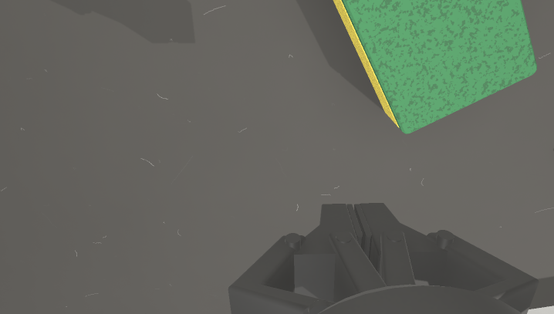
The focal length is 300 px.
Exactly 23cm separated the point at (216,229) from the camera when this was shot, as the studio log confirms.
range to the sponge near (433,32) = 12.8cm.
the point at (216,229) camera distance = 23cm.
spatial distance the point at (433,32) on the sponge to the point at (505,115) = 9.2cm.
